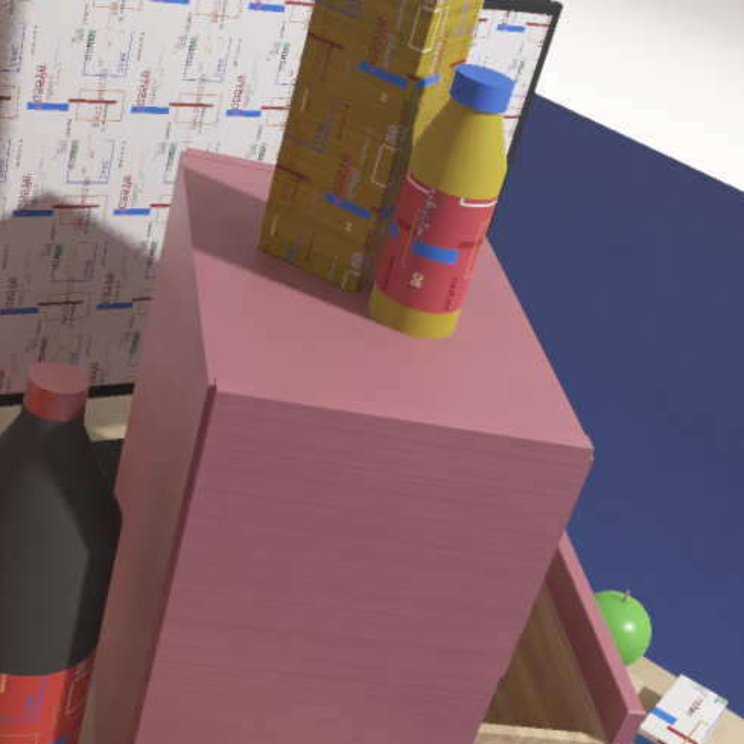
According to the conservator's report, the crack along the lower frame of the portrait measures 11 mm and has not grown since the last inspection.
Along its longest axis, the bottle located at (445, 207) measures 138 mm.
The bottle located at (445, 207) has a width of 46 mm.
